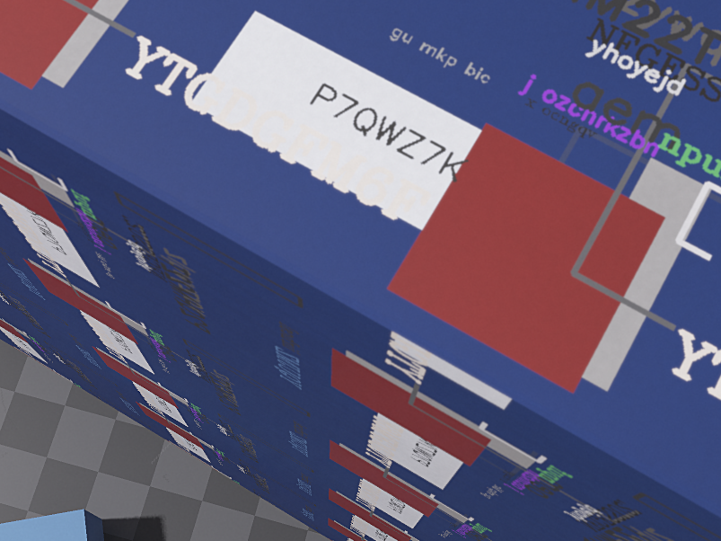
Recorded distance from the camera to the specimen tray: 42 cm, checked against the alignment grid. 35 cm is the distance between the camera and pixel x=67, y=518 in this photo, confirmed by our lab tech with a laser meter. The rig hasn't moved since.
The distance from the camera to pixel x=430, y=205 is 12 cm.
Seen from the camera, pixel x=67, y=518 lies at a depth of 35 cm.
